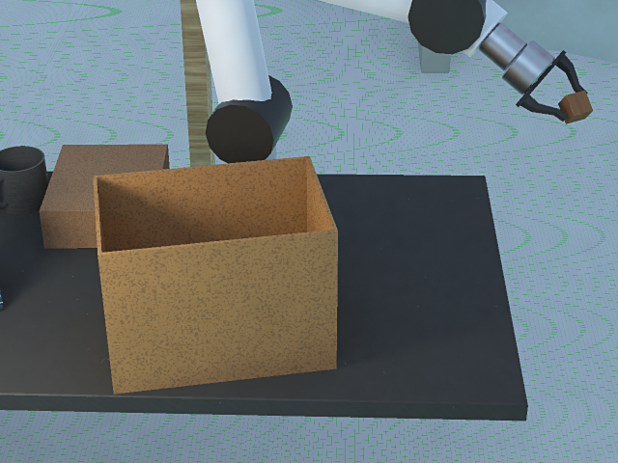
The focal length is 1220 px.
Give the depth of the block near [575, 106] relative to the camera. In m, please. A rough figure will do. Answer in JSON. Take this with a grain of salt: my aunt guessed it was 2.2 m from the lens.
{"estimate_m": 1.7}
